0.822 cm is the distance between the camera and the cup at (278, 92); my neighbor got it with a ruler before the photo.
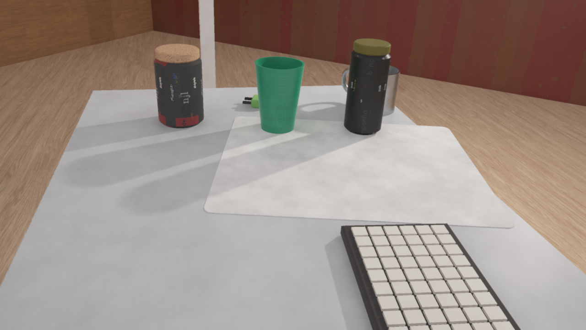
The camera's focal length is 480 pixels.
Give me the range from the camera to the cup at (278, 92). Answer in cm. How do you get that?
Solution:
0.822 cm can't be right, so I'll go by the picture.
Real span ≈ 13.4 cm
Edge pixels: (279, 56), (279, 133)
Apparent span = 133 − 56 = 77 px
Distance = focal length × real span / apparent span = 480 × 13.4 / 77 = 83.5 cm
